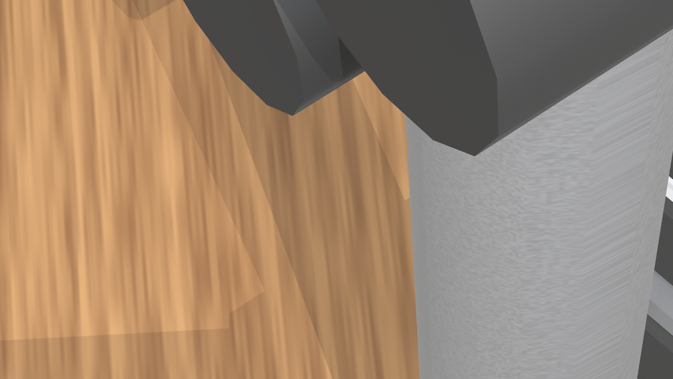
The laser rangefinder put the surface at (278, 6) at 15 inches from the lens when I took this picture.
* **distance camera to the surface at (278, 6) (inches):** 15
